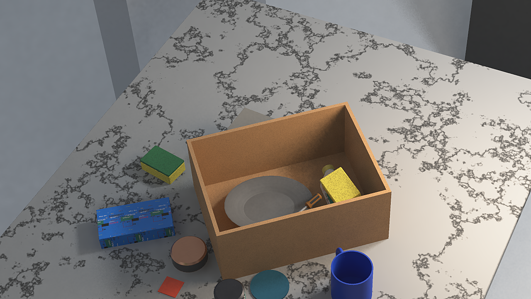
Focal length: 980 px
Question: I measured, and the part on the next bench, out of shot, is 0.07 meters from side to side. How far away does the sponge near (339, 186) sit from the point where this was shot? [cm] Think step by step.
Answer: Physical size ≈ 6.3 cm
Opposite edges: (328, 196), (350, 180)
Size in the image = √((350 - 328)² + (196 - 180)²) = 27 px
Depth = focal length × physical size / size in the image = 980 × 6.3 / 27 = 228.7 cm
